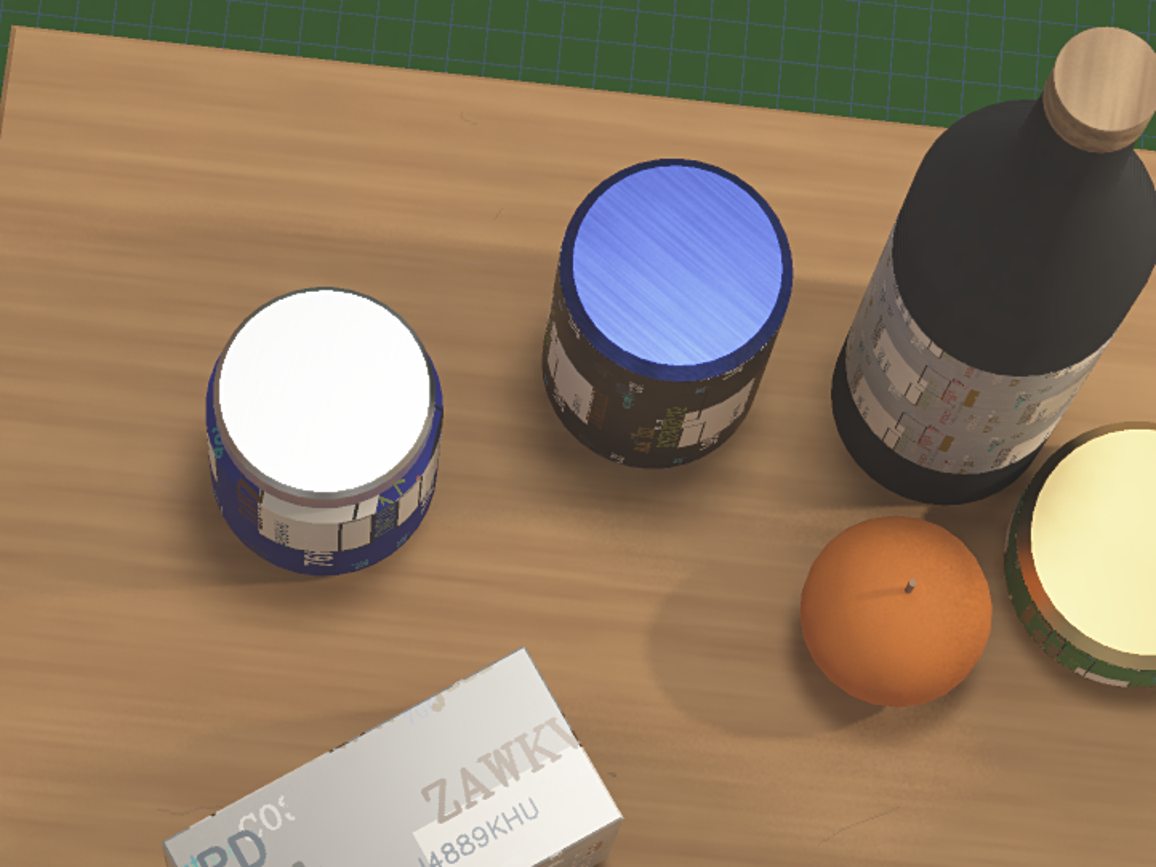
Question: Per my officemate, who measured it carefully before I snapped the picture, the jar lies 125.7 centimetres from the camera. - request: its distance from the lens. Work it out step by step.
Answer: Depth = 125.7 cm (given)
Answer: 125.7 cm
